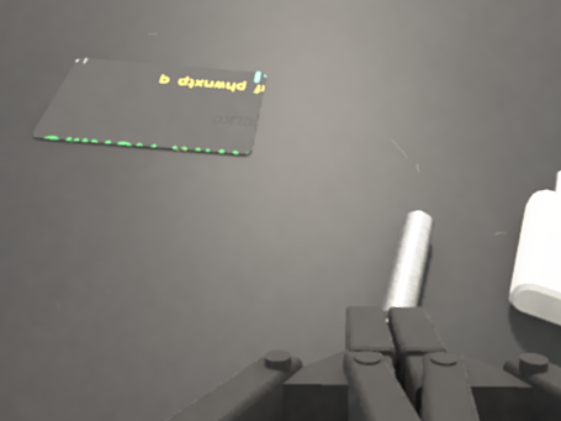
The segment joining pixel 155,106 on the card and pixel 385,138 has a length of 9.7 centimeters.
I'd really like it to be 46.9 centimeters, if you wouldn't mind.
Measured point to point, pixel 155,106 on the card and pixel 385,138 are 9.7 centimeters apart.
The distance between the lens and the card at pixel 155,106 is 22.4 centimeters.
